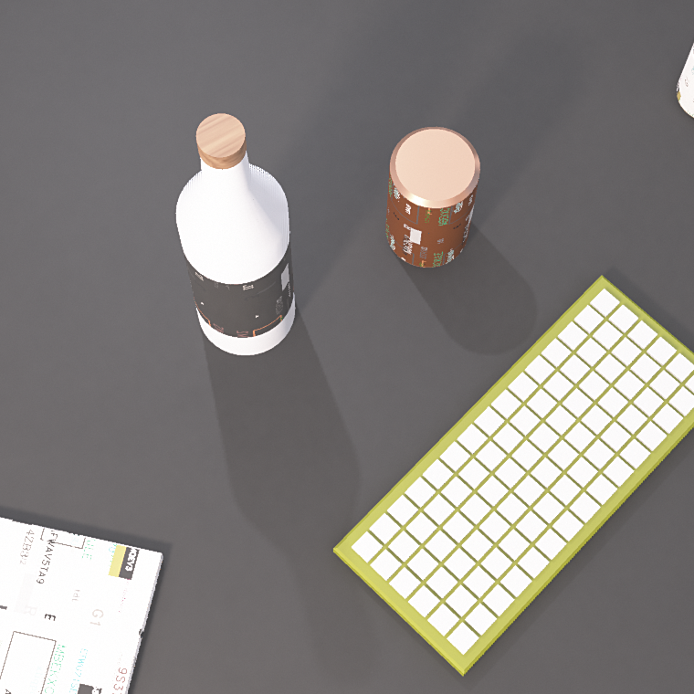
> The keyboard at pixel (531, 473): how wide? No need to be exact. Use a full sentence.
In reality, the keyboard at pixel (531, 473) is 13 centimetres wide.
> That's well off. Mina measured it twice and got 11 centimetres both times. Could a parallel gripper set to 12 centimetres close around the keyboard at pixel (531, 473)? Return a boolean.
True
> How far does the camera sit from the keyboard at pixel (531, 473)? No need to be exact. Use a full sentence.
Seen from the camera, the keyboard at pixel (531, 473) lies at a depth of 103 centimetres.
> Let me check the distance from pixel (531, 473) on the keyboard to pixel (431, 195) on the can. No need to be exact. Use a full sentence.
Taking depth into account, pixel (531, 473) on the keyboard and pixel (431, 195) on the can are 19 centimetres apart.
